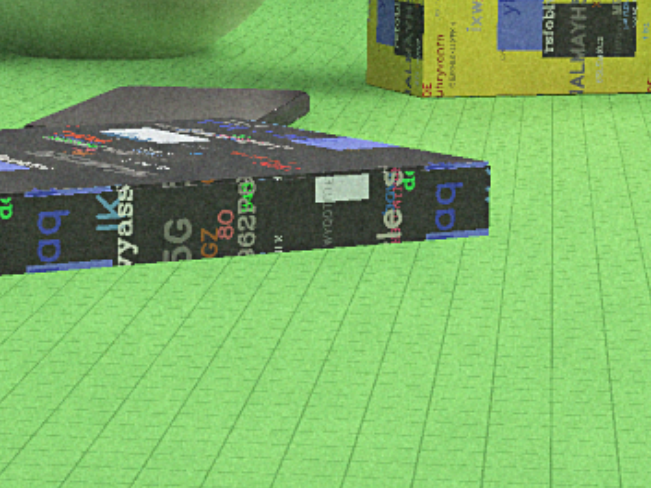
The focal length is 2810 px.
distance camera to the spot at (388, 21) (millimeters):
1104
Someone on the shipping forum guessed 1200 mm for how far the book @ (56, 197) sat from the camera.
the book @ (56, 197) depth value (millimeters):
645
